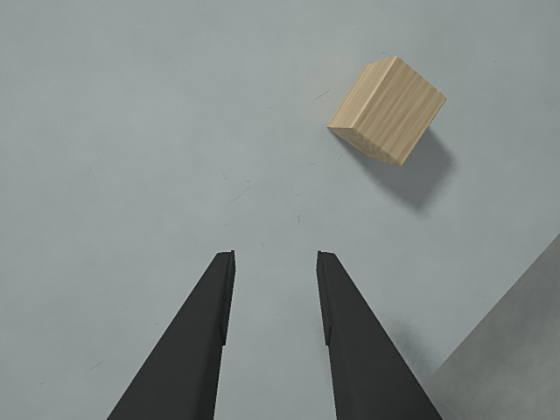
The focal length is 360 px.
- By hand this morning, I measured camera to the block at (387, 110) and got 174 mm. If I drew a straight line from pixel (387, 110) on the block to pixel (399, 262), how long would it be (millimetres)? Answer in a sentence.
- A straight line from pixel (387, 110) on the block to pixel (399, 262) would be 107 mm long.
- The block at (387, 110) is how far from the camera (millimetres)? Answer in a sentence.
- Relative to the camera, the block at (387, 110) sits at a depth of 174 mm.
